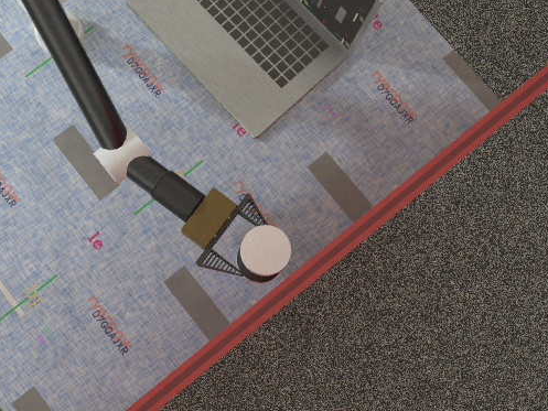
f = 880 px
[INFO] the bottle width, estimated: 6.4cm.
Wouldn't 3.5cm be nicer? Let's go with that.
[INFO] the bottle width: 6.4cm.
